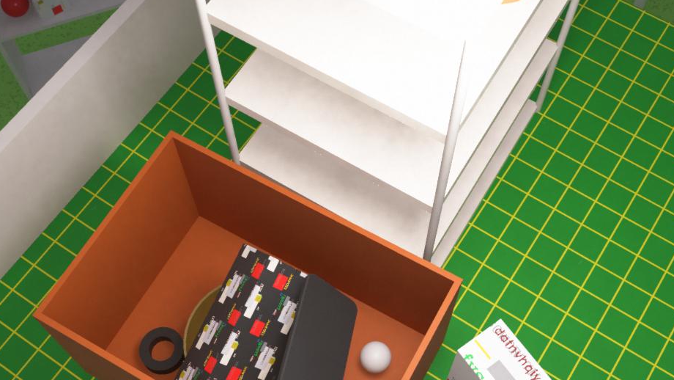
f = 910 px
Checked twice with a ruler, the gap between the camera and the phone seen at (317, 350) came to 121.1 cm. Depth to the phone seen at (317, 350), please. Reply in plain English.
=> It's 121.1 cm away.
